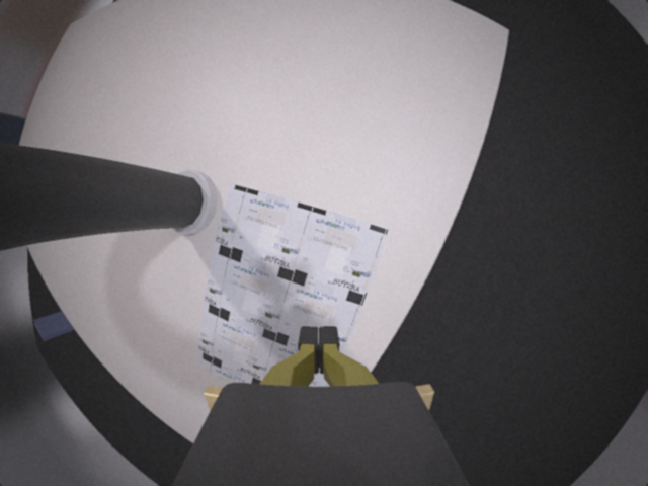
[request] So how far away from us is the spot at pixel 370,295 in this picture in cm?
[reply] 29.2
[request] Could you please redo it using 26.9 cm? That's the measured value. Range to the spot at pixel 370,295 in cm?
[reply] 26.9
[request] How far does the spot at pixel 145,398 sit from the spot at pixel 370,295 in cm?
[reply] 50.4
